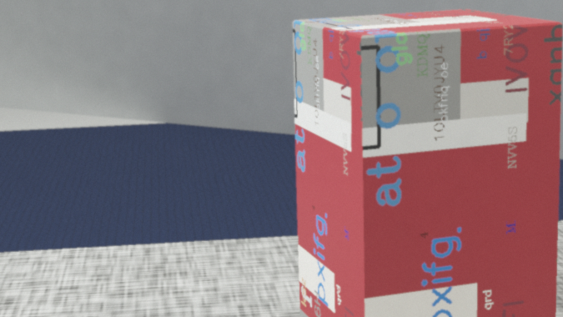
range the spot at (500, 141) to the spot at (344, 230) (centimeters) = 6
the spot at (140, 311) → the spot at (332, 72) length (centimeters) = 29
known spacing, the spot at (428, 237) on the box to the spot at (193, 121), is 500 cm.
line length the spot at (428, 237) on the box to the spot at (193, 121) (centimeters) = 500
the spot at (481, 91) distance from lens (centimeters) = 42
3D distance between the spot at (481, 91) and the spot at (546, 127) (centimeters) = 3
